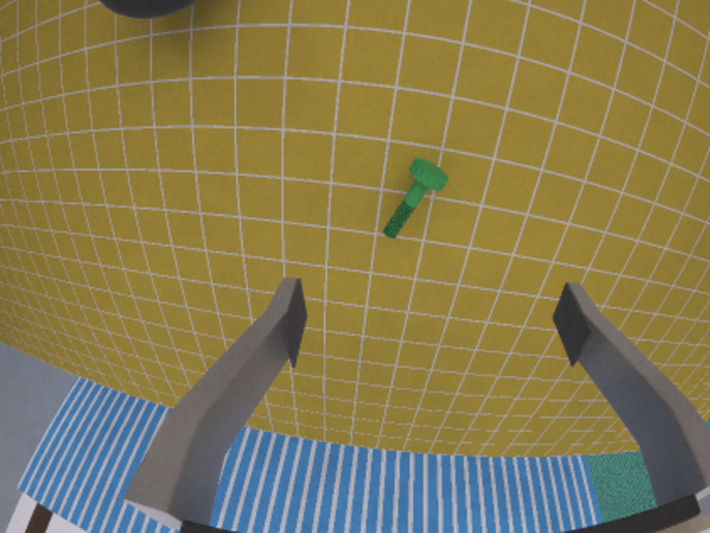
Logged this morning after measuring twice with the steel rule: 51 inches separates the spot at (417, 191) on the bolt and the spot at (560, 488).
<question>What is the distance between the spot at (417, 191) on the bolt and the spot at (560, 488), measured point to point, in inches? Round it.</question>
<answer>The distance from the spot at (417, 191) on the bolt to the spot at (560, 488) is 51 inches.</answer>
